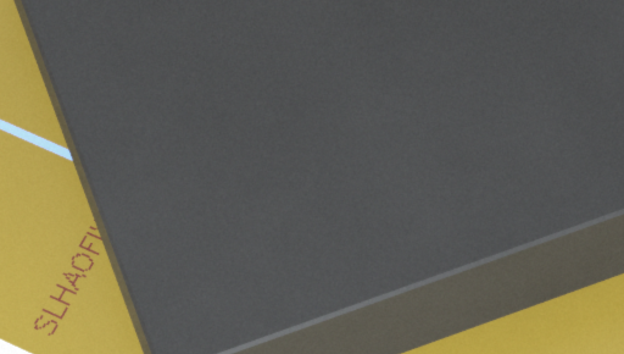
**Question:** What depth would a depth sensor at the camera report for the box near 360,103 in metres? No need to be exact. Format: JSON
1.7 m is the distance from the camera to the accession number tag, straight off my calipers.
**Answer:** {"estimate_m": 0.54}

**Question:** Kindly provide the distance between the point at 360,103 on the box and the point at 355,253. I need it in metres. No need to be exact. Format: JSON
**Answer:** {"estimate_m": 0.03}

